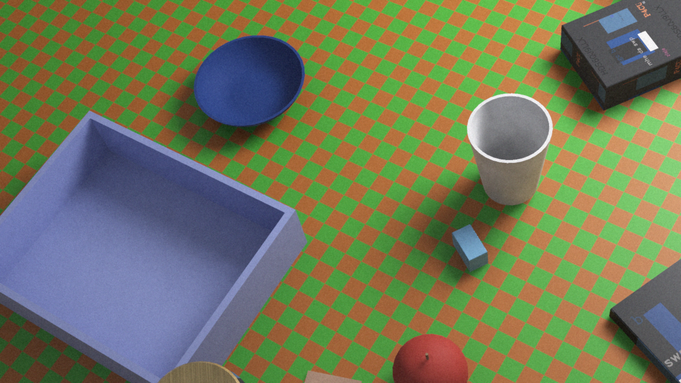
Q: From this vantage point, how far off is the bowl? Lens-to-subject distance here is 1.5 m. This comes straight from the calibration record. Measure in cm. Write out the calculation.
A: Distance = 150.0 cm (given)
Answer: 150.0 cm
